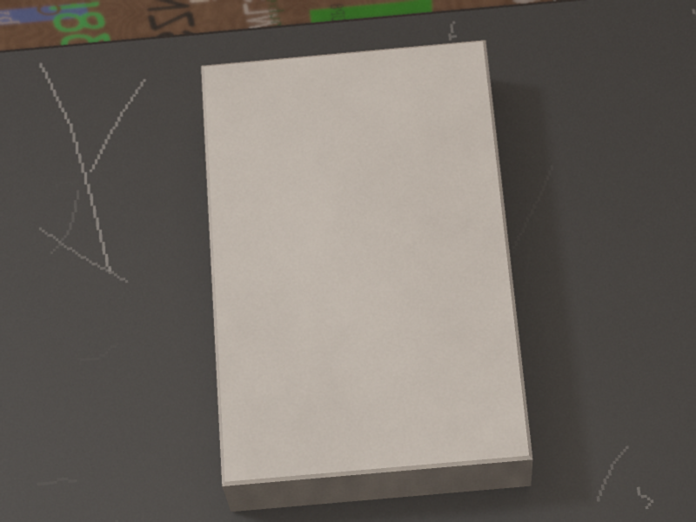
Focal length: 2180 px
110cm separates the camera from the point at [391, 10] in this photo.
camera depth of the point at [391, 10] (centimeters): 110
